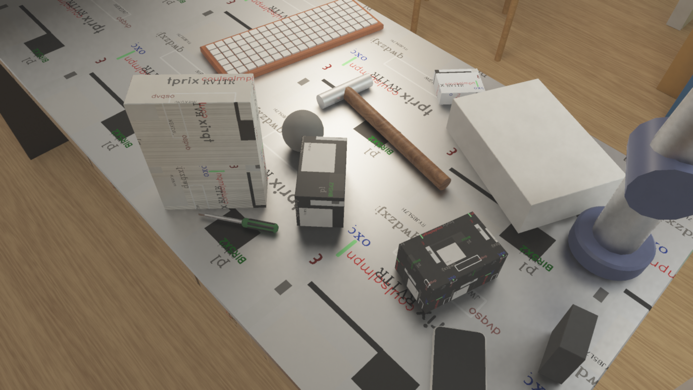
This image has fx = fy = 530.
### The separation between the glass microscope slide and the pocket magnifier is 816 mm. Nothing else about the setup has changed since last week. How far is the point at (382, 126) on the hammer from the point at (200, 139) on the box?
About 331 mm

